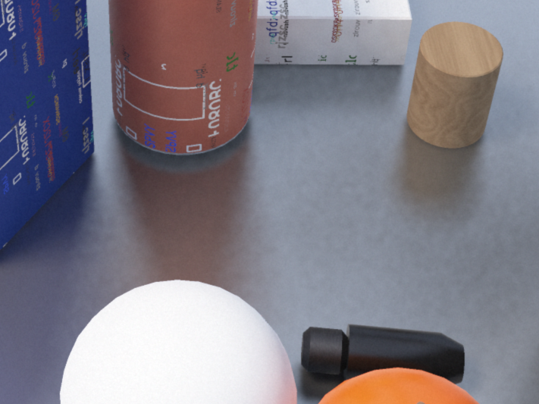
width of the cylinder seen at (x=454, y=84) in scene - 2.9 centimeters
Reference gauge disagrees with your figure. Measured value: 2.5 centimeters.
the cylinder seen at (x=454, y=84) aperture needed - 2.5 centimeters
